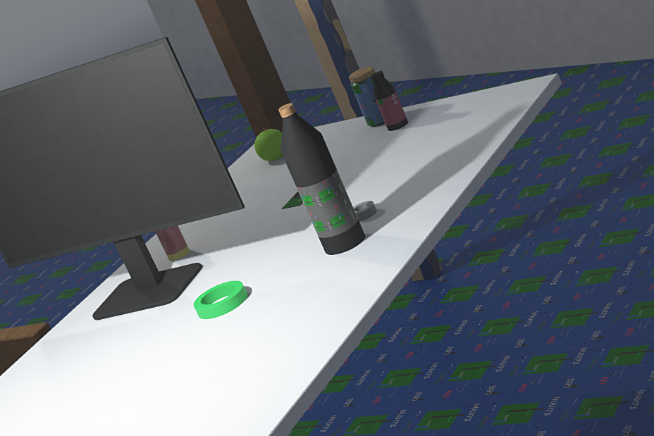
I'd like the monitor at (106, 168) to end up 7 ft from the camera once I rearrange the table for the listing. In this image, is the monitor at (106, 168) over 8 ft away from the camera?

Yes

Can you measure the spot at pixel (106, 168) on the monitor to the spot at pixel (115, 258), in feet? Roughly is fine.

11 ft or so.

